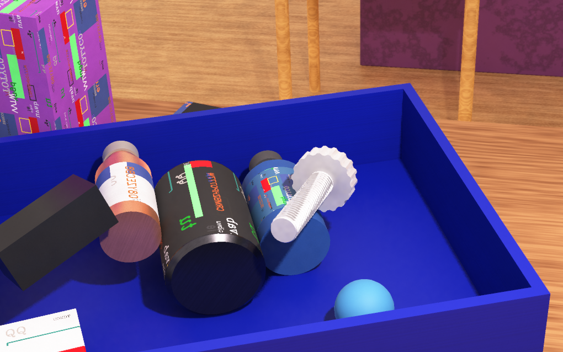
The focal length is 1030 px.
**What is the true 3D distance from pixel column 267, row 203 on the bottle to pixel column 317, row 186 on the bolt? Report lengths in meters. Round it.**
0.06 metres

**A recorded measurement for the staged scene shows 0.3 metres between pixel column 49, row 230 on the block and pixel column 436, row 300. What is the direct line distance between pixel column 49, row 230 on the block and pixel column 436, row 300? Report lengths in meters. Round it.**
0.3 metres

